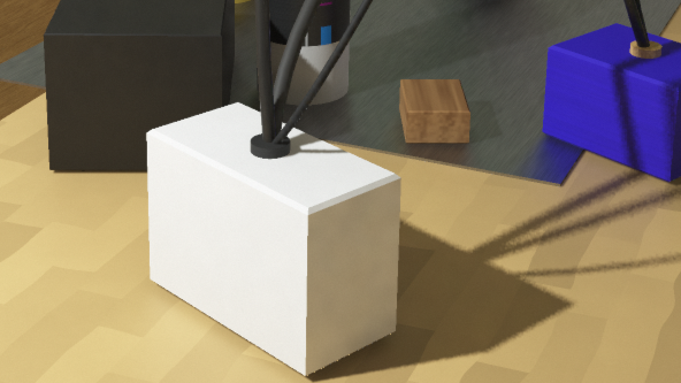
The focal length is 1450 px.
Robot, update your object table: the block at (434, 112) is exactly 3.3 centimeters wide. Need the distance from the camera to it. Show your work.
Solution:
Real size ~ 3.3 cm (as stated)
Endpoints: (399, 111), (469, 111)
Size in the image = 469 - 399 = 70 px
Distance = focal length * real size / size in the image = 1450 * 3.3 / 70 = 68.4 cm
